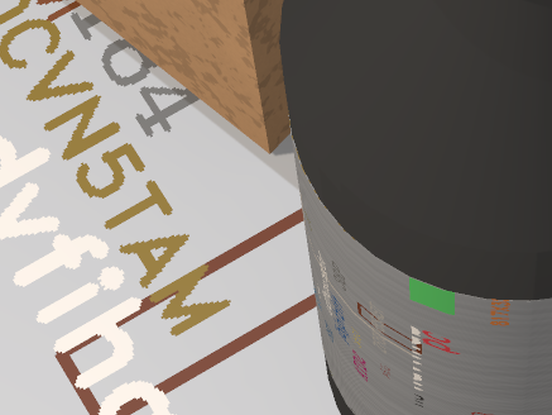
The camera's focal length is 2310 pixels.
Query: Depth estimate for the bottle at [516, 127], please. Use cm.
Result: 26.6 cm.
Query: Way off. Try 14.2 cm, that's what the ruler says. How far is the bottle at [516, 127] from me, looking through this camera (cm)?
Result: 14.2 cm.
